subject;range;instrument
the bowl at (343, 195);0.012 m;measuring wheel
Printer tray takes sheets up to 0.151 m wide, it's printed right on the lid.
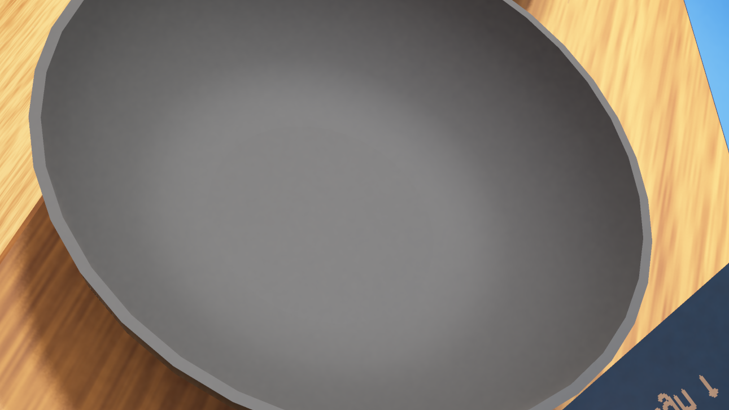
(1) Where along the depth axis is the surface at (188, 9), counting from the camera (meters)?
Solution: 0.33 m
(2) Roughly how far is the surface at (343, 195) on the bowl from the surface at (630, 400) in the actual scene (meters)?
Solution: 0.133 m
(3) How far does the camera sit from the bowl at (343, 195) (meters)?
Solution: That 0.012 m doesn't fit this picture. I'd estimate 0.335 m.
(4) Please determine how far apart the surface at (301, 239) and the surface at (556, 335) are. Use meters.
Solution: 0.082 m
